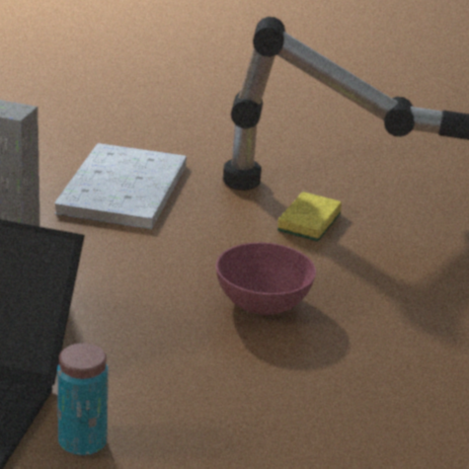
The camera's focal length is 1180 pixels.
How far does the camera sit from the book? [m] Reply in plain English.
About 2.03 m from the camera.
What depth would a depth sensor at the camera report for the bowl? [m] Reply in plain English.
Roughly 1.8 m.
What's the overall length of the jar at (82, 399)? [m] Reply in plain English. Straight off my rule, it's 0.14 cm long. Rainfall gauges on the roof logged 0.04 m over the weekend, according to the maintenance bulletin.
It looks closer to 0.14 m, so I'd double-check that 0.14 cm.
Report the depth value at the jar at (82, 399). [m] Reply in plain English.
1.39 m from the camera.
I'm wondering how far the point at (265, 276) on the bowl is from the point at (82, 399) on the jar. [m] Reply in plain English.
Just about 0.49 m.
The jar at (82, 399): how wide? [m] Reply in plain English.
Around 0.06 m across.
